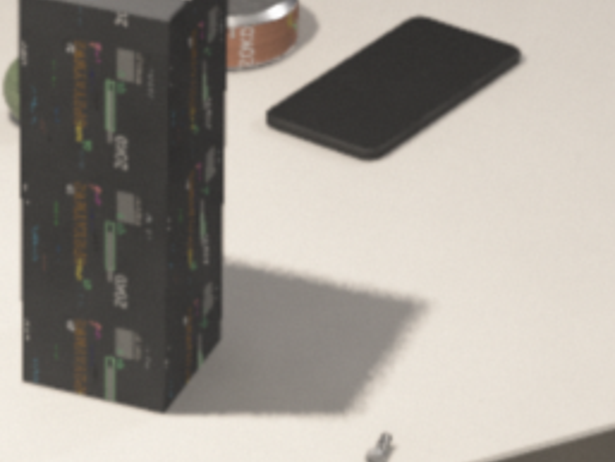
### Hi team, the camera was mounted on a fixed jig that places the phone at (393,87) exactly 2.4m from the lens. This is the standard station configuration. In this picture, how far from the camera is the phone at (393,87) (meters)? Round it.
2.4m.

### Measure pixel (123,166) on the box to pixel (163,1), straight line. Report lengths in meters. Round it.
0.1m.

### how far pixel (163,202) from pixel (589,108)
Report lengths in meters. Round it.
0.5m.

